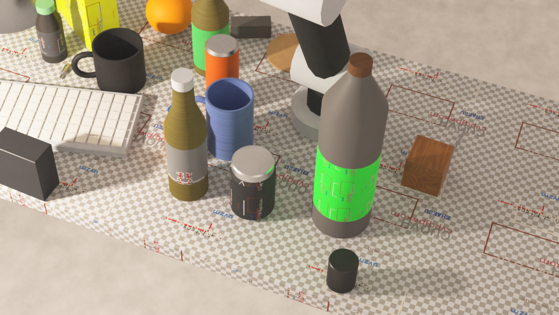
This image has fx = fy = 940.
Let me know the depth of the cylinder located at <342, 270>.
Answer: 4.2 ft.
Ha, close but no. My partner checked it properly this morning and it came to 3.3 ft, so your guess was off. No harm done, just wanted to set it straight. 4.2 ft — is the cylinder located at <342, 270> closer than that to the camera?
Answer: Yes.
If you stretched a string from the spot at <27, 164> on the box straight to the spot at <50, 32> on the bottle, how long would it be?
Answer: 0.8 ft.
